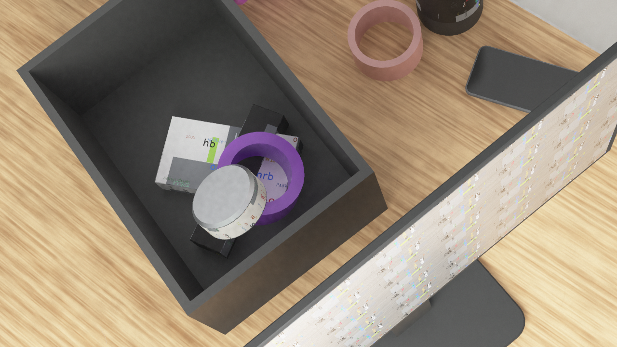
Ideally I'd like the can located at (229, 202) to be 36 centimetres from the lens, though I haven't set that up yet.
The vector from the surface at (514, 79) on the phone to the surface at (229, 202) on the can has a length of 41 centimetres.
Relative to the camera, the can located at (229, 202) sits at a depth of 114 centimetres.
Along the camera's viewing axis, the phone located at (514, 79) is 129 centimetres out.
